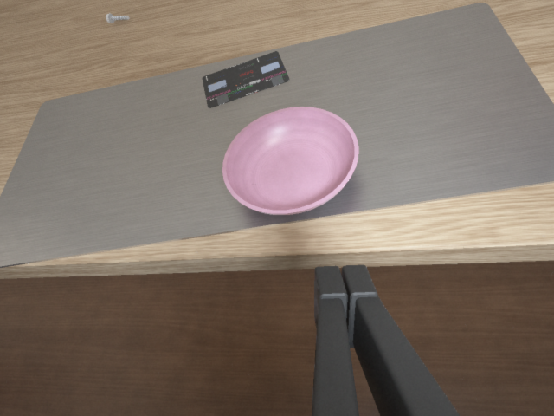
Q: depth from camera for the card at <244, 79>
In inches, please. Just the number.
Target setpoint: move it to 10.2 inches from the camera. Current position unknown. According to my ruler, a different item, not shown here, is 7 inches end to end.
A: 15.9
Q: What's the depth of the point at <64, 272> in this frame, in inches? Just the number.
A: 13.5
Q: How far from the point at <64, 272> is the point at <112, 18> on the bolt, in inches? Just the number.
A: 14.7
